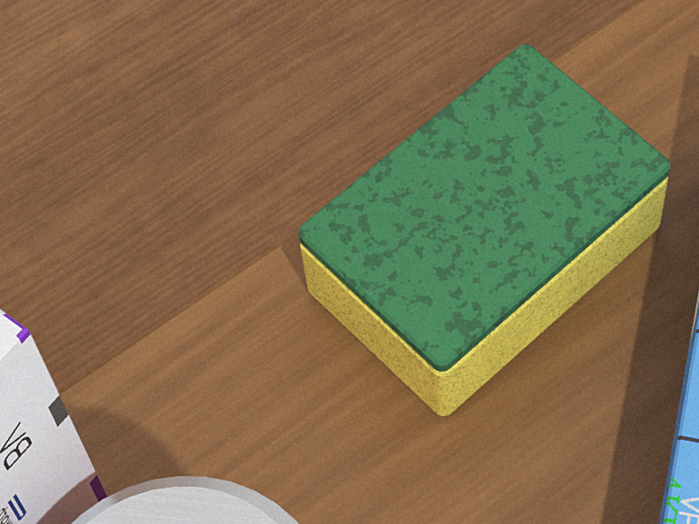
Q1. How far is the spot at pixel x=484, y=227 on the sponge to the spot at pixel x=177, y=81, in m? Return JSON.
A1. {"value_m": 1.072}

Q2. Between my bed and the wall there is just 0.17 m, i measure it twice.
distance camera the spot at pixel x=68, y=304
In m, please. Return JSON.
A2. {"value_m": 1.487}

